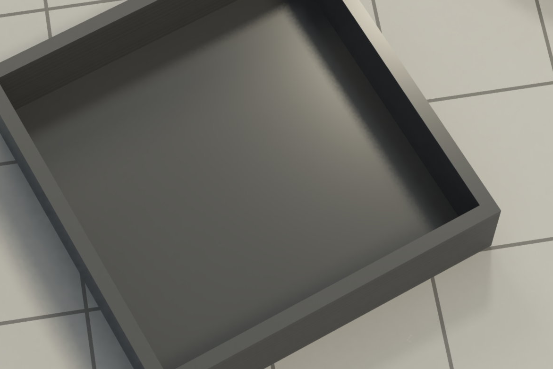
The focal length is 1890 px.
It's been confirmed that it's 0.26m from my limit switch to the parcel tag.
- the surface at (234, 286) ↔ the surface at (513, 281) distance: 0.09m.
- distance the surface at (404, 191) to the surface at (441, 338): 0.05m.
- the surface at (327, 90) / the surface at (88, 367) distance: 0.12m.
